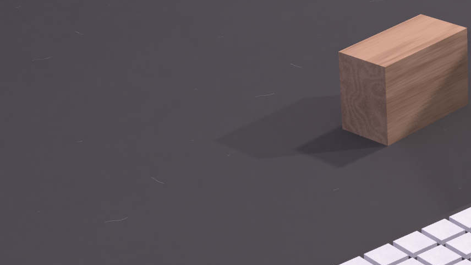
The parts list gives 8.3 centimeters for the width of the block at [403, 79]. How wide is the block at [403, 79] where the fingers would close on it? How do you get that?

Physical size ≈ 8.3 cm (given)
Answer: 8.3 cm
